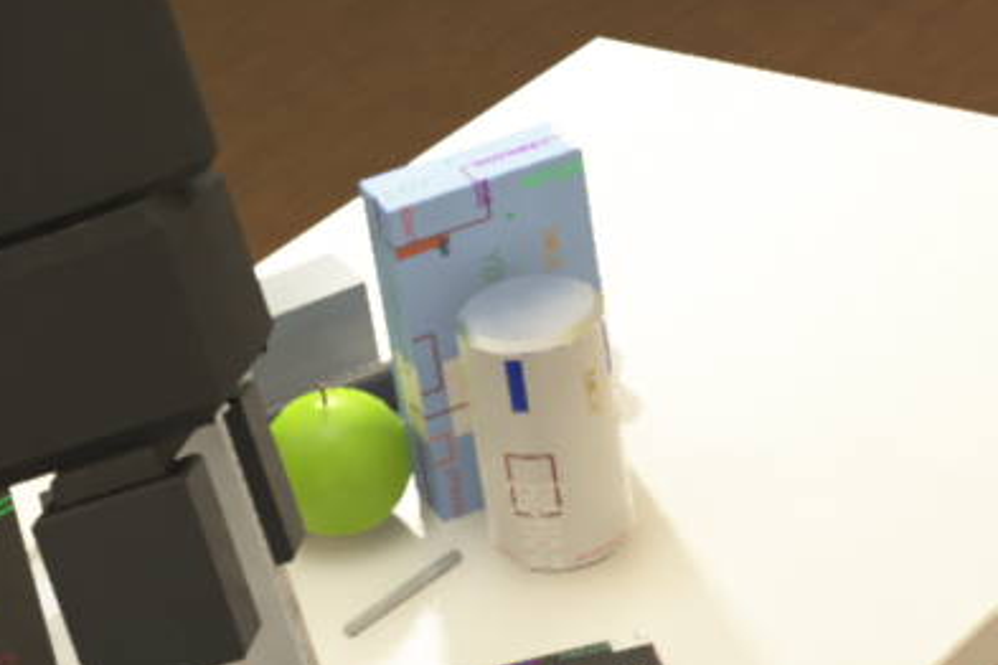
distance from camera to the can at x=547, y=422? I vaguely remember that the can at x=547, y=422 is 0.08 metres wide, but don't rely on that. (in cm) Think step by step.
Physical span ≈ 6.4 cm
Edge pixels: (476, 435), (618, 411)
Span in pixels = √((618 − 476)² + (435 − 411)²) = 144 px
Focal length ≈ 3090 px
Distance = focal length × physical span / span in pixels = 3090 × 6.4 / 144 = 137.3 cm
